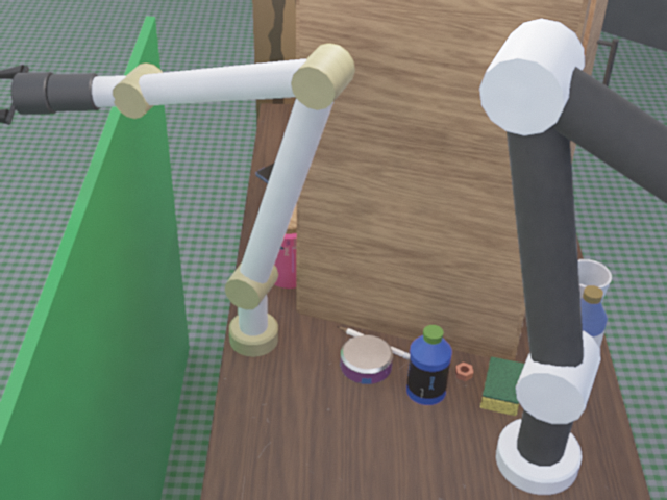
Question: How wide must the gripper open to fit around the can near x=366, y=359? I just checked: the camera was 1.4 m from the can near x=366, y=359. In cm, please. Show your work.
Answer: Depth ≈ 140.0 cm (given)
Edges: (341, 359), (392, 359)
Apparent size = 392 - 341 = 51 px
Focal length ≈ 960 px
True size = depth × apparent size / focal length = 140.0 × 51 / 960 = 7.4 cm
